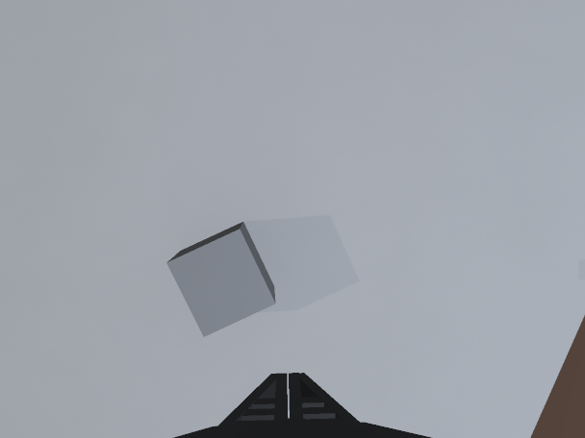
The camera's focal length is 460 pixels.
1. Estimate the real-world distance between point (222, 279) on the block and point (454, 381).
14.3 centimeters
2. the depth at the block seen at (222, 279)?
20.5 centimeters
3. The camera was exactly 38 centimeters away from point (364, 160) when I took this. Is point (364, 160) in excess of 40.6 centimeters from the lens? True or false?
false
